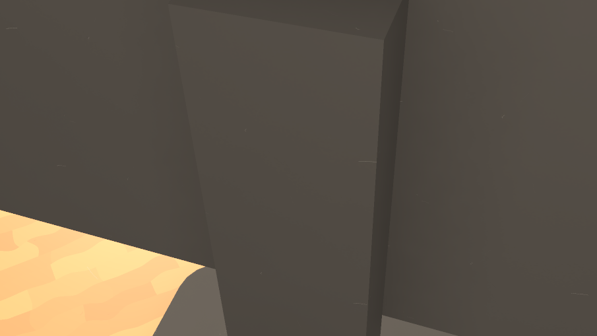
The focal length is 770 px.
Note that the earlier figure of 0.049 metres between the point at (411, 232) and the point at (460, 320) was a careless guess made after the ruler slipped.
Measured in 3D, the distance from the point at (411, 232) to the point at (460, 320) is 0.047 metres.
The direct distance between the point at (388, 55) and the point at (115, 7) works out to 0.094 metres.
